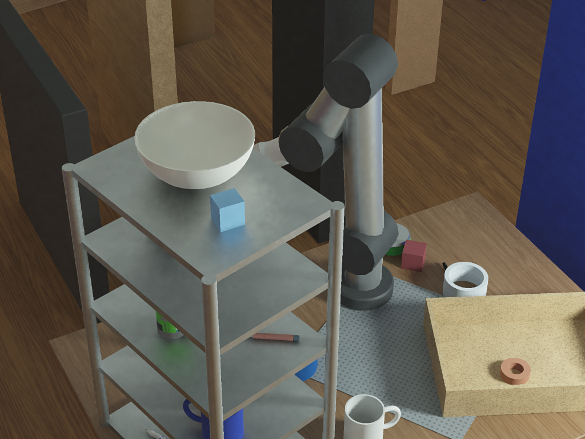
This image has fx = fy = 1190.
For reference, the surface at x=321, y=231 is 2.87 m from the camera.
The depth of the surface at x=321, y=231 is 2.87 m.
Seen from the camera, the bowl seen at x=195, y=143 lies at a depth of 1.44 m.
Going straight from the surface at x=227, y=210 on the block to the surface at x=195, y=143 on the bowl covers 0.16 m.
